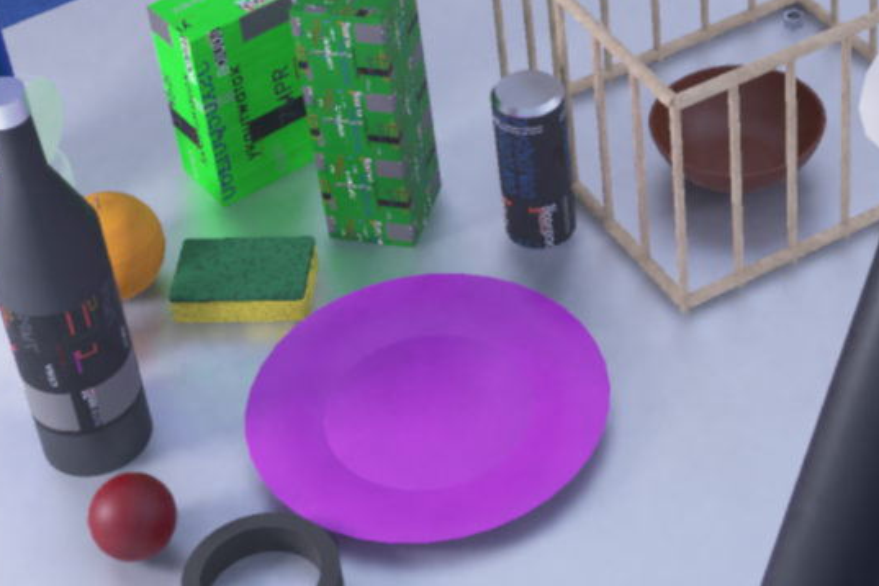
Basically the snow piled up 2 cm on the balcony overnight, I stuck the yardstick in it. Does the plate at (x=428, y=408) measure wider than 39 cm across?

nope

